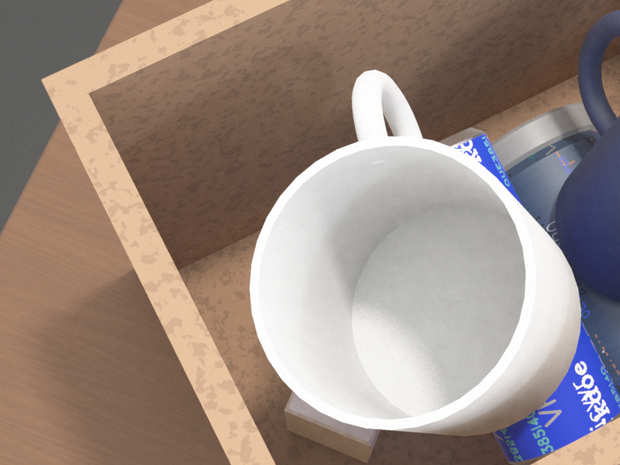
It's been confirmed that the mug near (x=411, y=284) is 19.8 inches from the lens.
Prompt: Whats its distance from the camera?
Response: From what you told me, 19.8 inches.

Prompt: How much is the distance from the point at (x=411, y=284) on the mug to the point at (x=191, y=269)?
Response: I get 6.7 inches.

